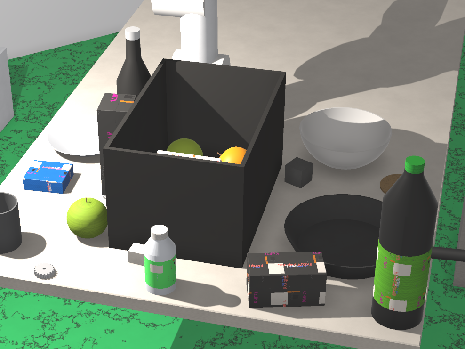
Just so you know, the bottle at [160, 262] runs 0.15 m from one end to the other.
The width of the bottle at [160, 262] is 0.06 m.
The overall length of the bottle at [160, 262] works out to 0.15 m.
